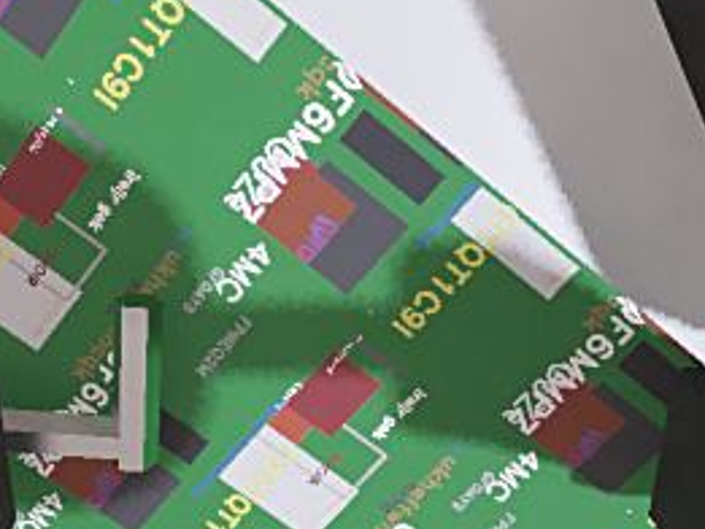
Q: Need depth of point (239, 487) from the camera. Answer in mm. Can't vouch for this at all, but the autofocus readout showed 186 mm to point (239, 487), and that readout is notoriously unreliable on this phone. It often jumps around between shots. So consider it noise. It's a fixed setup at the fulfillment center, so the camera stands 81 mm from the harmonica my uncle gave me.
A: Approximately 123 mm.
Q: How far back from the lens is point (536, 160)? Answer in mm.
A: Approximately 128 mm.
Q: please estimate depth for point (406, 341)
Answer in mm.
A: Approximately 118 mm.
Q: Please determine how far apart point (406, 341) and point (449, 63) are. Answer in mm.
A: Approximately 42 mm.
